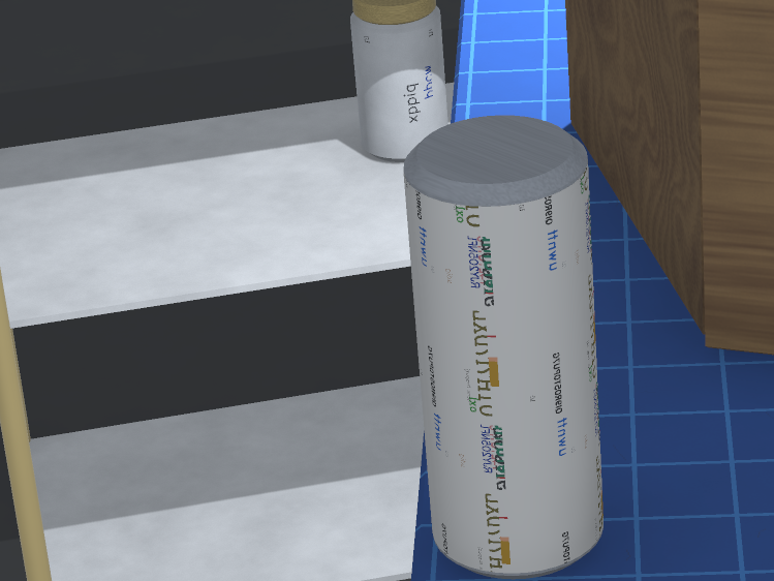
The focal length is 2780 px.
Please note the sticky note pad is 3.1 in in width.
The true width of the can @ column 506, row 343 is 2.1 in.
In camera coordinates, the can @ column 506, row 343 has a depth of 31.4 in.
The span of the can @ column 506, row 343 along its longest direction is 5.5 in.
